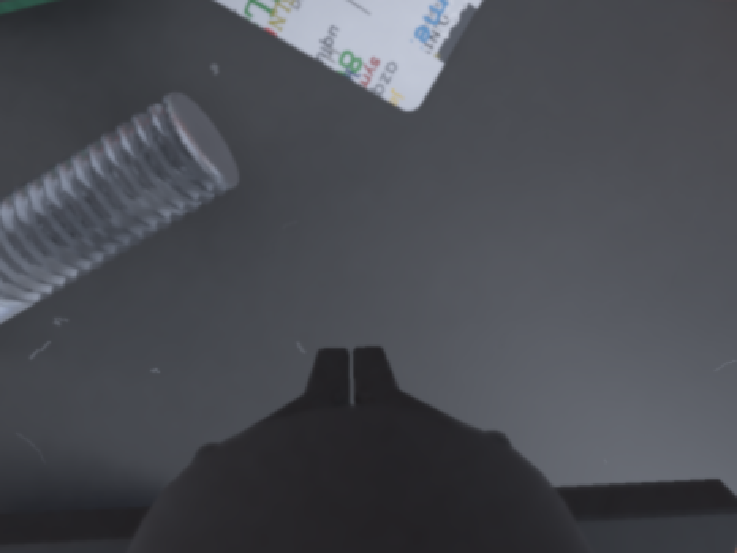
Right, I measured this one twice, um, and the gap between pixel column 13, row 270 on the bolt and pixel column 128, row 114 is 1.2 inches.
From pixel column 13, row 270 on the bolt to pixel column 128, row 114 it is 1.2 inches.
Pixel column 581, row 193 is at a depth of 3.9 inches.
